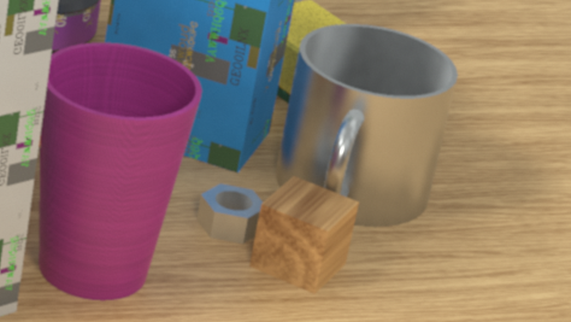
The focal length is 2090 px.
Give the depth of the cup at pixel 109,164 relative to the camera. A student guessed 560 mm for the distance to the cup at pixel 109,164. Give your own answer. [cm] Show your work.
True span: about 6.9 cm
Edge pixels: (40, 162), (175, 181)
Span in pixels = sqrt((175 - 40)^2 + (181 - 162)^2) = 136 px
Distance from the camera = focal length * true span / span in pixels = 2090 * 6.9 / 136 = 106.0 cm
